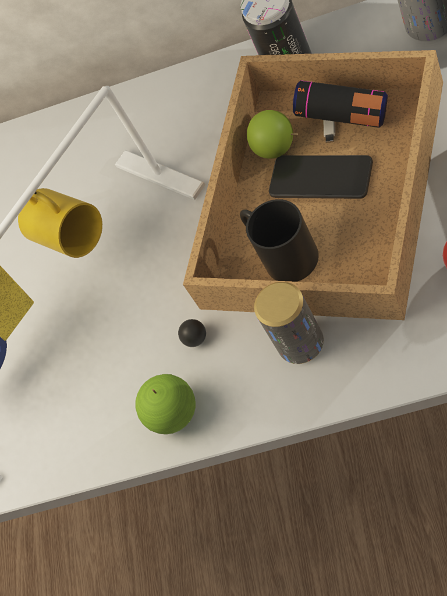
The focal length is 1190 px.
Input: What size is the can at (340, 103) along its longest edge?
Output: 0.14m.
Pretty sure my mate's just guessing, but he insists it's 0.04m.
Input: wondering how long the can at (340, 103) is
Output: 0.14m.
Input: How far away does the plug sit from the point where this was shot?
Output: 1.79m.
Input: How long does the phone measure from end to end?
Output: 0.15m.
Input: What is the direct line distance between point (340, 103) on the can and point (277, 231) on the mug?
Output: 0.21m.
